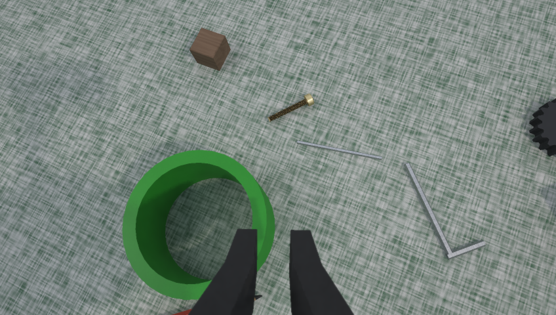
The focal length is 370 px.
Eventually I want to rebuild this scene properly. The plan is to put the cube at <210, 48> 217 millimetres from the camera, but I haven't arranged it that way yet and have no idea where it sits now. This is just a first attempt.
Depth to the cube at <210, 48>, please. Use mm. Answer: 293 millimetres
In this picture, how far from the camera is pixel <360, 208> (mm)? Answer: 270 millimetres
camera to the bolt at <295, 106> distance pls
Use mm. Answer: 290 millimetres
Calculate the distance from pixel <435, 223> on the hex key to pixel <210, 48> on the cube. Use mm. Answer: 215 millimetres
